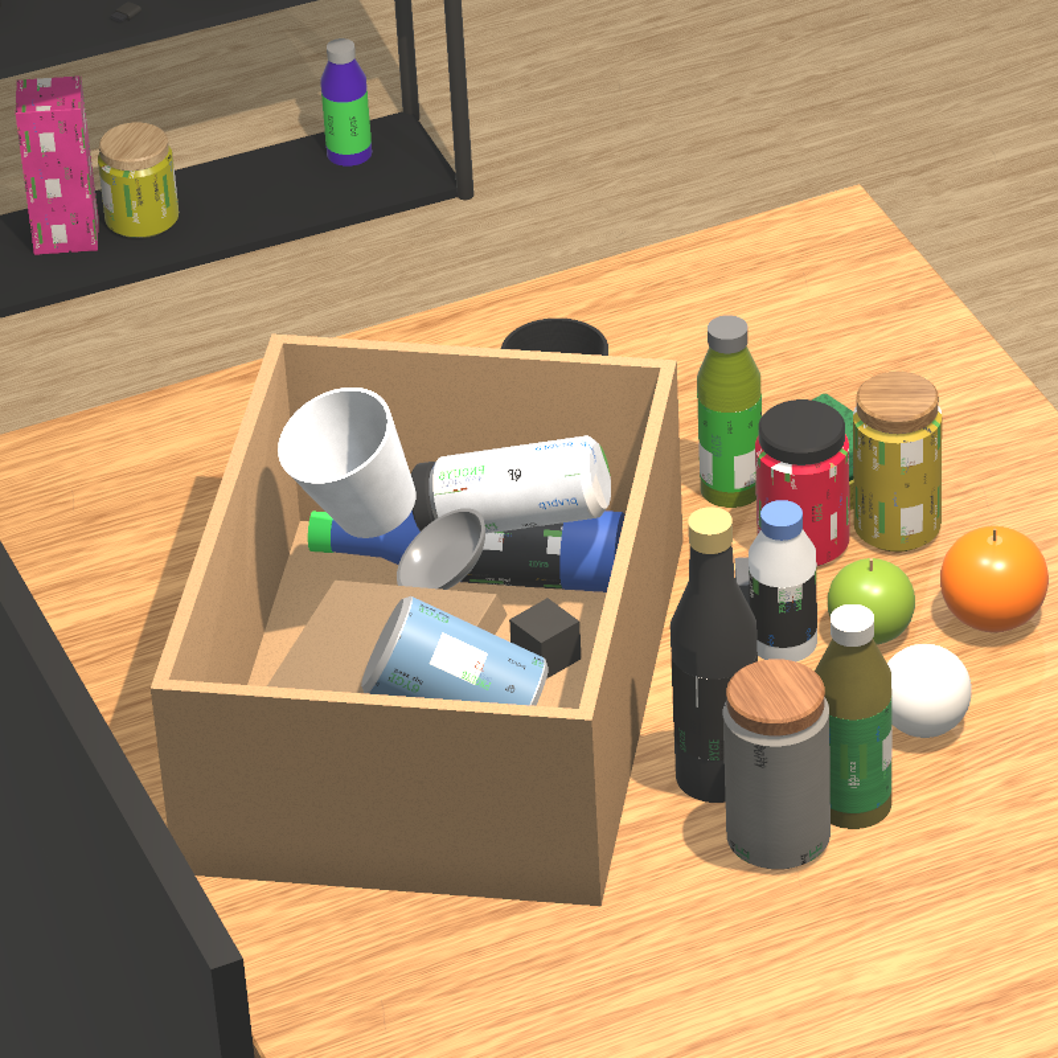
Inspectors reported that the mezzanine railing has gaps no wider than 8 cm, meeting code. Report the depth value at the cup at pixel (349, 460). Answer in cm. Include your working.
Real size ≈ 10.8 cm
Opposite edges: (303, 405), (410, 511)
Size in the image = sqrt((410 - 303)^2 + (511 - 405)^2) = 151 px
Focal length ≈ 4990 px
Depth = focal length * real size / size in the image = 4990 * 10.8 / 151 = 356.9 cm
